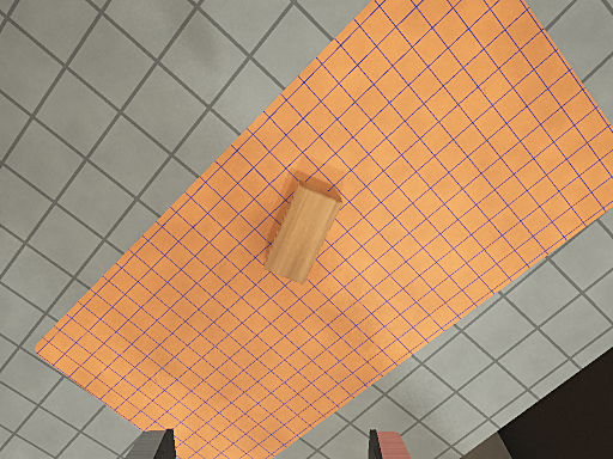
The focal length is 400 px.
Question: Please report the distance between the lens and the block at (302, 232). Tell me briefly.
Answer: It's 0.302 meters away.

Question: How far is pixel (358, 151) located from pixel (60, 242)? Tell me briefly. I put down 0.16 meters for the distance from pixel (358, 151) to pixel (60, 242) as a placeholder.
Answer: Around 0.249 meters, point to point.

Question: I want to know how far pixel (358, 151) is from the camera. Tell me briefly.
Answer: 0.301 meters or so.

